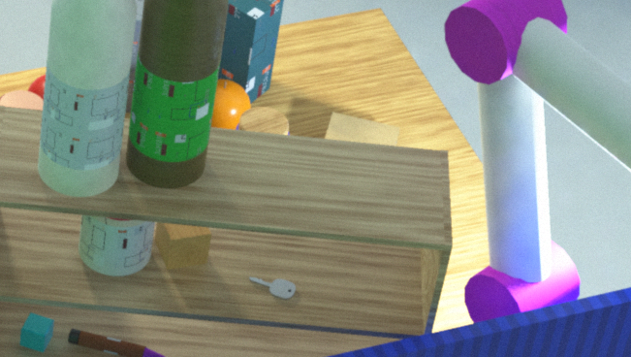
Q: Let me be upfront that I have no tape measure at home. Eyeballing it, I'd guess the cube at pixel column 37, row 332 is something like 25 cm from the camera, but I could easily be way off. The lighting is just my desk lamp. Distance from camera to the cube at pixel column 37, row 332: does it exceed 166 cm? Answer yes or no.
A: yes
